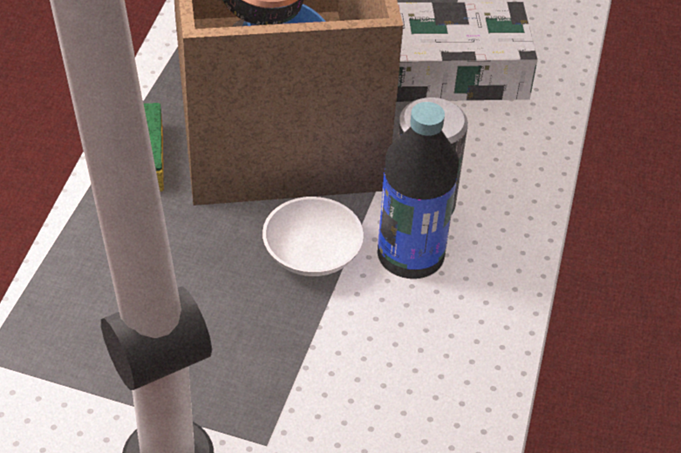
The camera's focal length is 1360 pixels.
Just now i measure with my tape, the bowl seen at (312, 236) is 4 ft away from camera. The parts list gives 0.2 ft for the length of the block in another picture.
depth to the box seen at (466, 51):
4 ft
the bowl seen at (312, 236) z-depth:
4 ft
